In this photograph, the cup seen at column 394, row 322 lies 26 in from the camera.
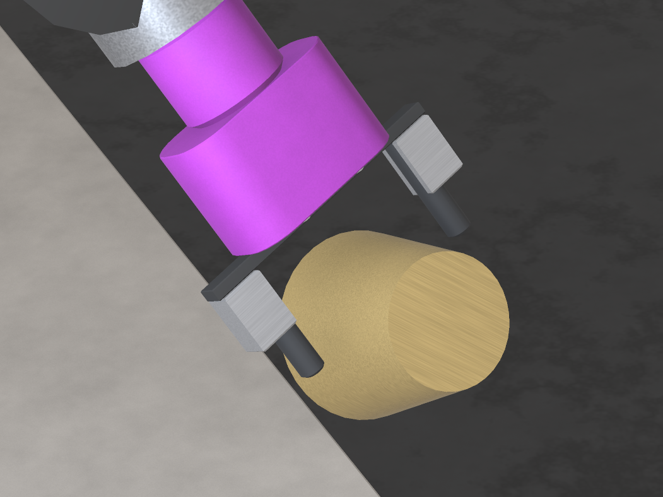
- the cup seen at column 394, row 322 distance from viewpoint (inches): 26
